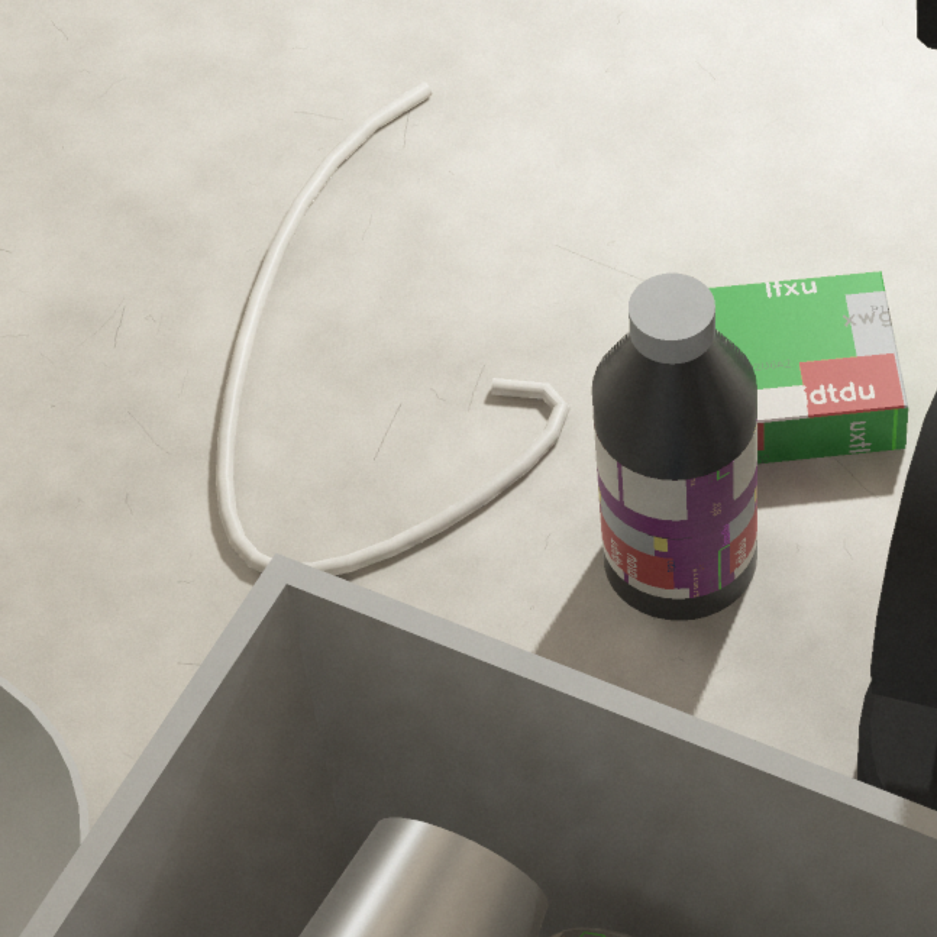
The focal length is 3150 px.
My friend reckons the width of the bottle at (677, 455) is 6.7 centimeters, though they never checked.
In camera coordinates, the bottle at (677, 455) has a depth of 111.1 centimeters.
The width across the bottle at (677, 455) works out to 5.8 centimeters.
